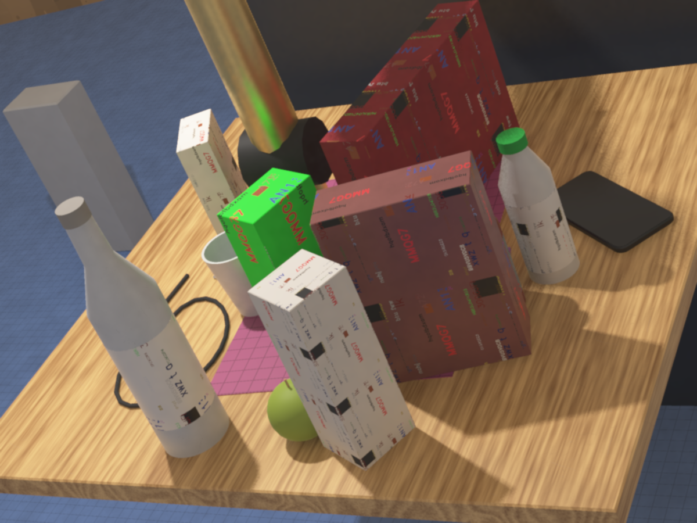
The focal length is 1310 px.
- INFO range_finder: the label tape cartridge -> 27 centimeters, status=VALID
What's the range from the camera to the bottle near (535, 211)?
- 134 centimeters
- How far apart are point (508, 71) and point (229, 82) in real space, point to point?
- 54 centimeters
